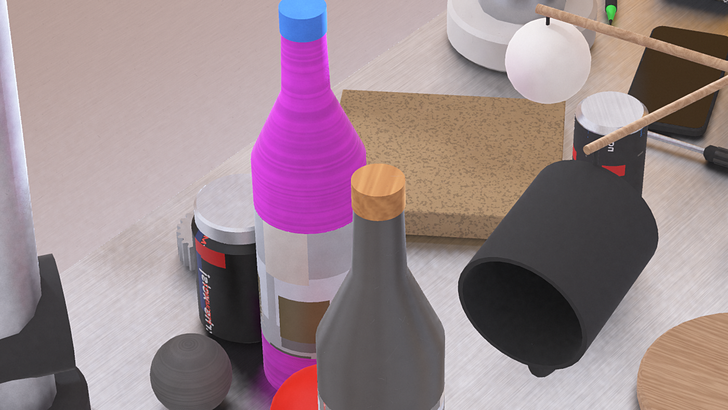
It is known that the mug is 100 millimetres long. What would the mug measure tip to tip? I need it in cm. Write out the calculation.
Real size = 10.0 cm (as stated)
So the length is 10.0 cm.
